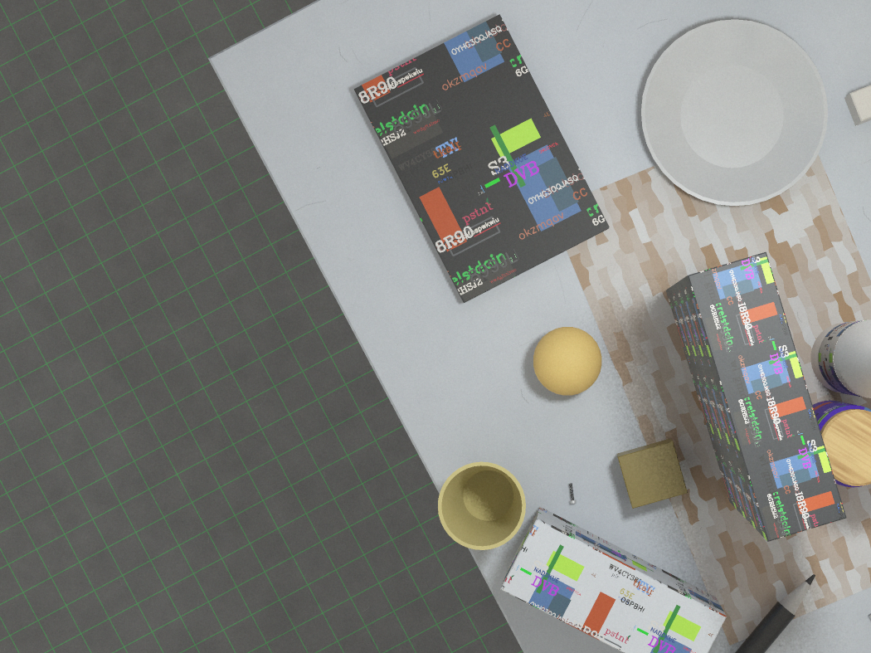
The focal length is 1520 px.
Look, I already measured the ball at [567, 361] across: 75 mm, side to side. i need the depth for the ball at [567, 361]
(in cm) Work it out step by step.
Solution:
True size = 7.5 cm (your figure)
Opposite edges: (533, 361), (601, 361)
Apparent size = 601 − 533 = 68 px
Depth = focal length × true size / apparent size = 1520 × 7.5 / 68 = 167.6 cm
